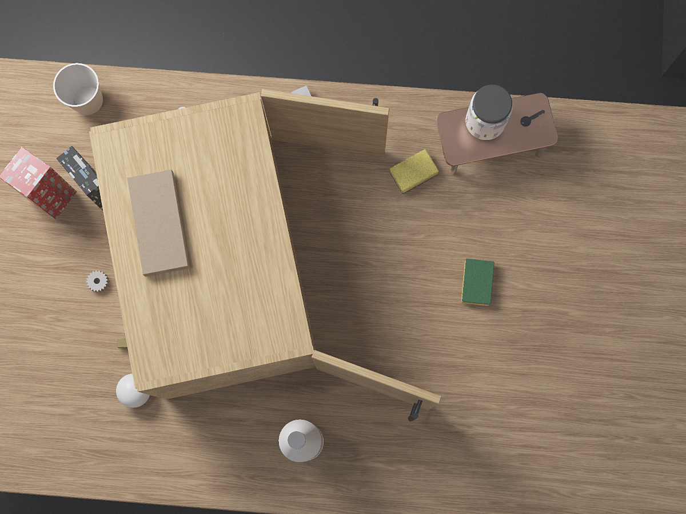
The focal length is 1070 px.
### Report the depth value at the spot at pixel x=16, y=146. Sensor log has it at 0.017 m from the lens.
Roughly 2.24 m. The 0.017 m figure must have the wrong number or unit.

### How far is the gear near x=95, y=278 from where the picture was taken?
2.17 m.

